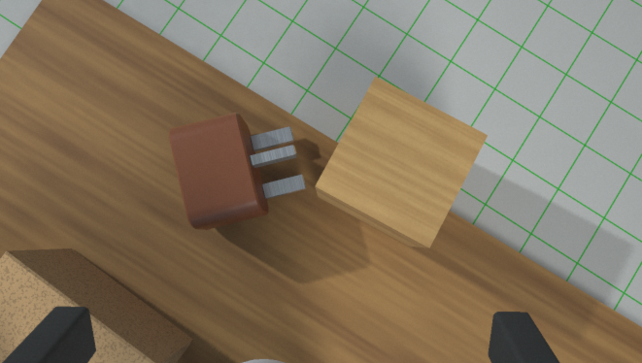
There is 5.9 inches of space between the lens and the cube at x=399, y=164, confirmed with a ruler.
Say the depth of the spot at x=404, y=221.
5.8 inches

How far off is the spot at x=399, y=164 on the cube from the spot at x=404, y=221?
0.7 inches

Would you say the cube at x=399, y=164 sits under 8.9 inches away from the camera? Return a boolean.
true

